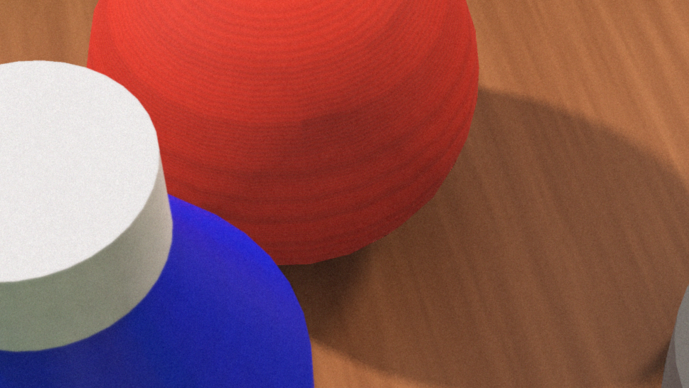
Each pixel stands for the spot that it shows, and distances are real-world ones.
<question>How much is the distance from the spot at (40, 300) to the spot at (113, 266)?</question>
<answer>roughly 0.8 cm</answer>
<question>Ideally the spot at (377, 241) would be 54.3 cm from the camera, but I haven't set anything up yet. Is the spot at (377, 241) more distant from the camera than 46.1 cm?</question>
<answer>no</answer>
